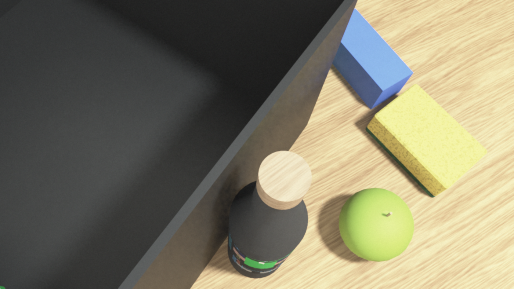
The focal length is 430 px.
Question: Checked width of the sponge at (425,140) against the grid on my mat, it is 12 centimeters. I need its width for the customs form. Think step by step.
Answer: Real span = 12.0 cm (as stated)
So the width is 12.0 cm.
